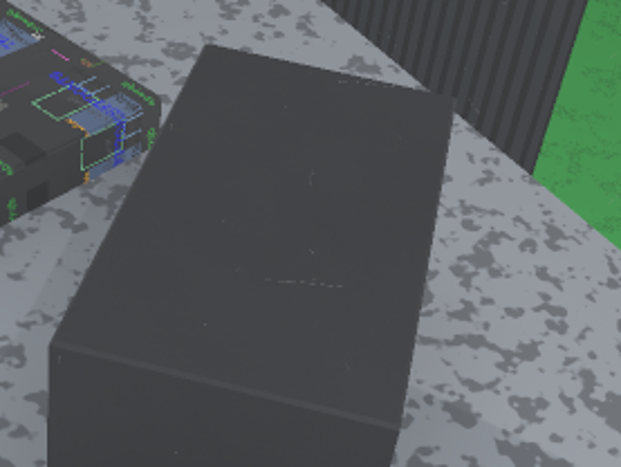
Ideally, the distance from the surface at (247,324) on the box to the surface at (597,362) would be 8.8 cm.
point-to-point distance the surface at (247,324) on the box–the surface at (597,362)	13.7 cm.
